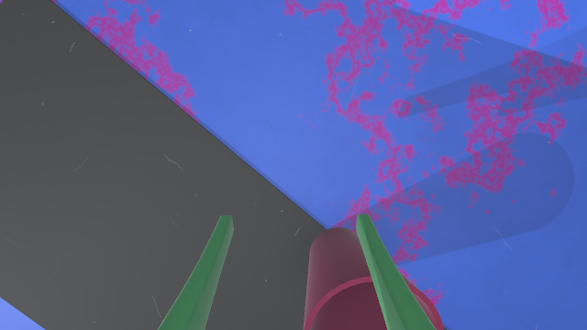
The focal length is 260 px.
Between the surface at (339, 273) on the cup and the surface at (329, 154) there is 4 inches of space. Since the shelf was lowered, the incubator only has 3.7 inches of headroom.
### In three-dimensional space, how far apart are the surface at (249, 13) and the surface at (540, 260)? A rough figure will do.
12 inches

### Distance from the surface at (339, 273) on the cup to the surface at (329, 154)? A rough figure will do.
4 inches

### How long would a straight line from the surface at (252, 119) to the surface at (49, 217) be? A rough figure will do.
7 inches

